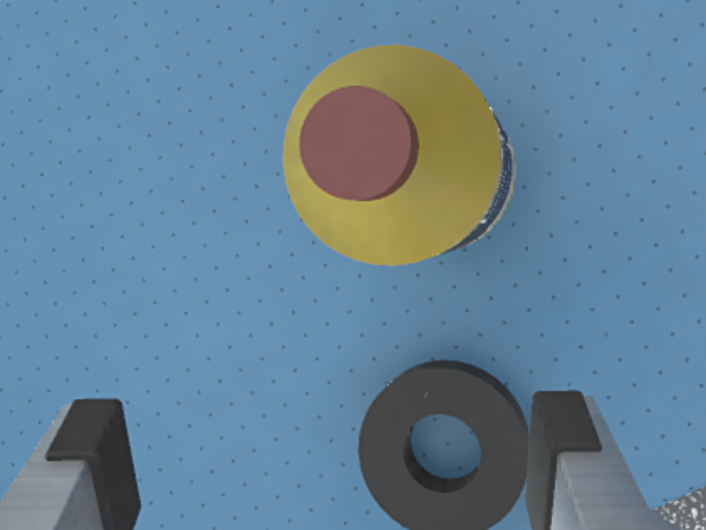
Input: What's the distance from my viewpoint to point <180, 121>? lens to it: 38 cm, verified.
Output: That's 38 cm.
